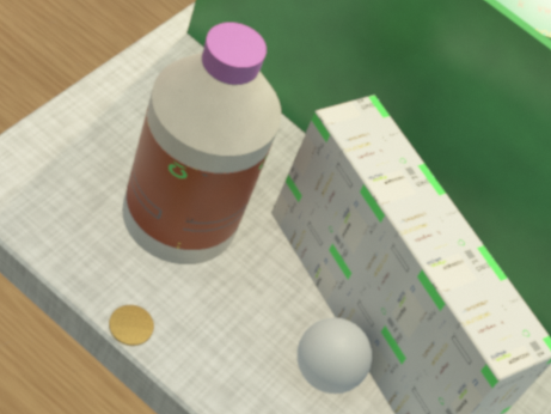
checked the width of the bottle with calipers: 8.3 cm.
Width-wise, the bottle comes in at 8.3 cm.
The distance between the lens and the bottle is 68.9 cm.
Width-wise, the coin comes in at 3 cm.
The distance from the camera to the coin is 74.3 cm.
